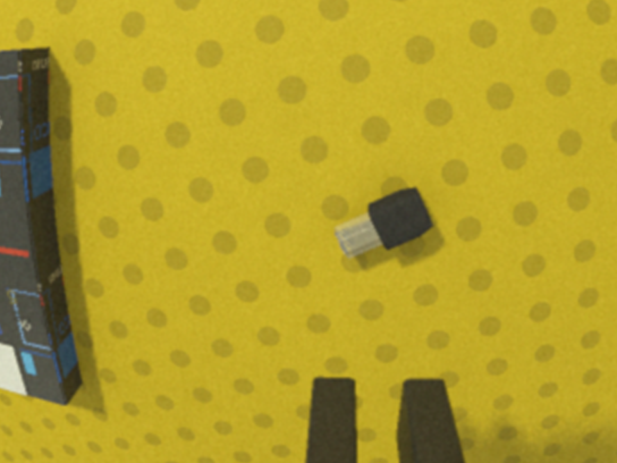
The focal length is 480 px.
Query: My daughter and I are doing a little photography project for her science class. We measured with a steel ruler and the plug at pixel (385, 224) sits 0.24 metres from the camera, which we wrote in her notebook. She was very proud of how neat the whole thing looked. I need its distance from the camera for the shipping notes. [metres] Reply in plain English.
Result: 0.24 metres, going by the figure you gave.
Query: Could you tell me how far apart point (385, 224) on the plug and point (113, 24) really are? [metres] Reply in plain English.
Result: Straight line: 0.183 metres.
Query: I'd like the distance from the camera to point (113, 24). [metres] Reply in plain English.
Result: Depth: 0.233 metres.
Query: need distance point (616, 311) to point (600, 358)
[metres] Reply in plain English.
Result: Straight line: 0.038 metres.
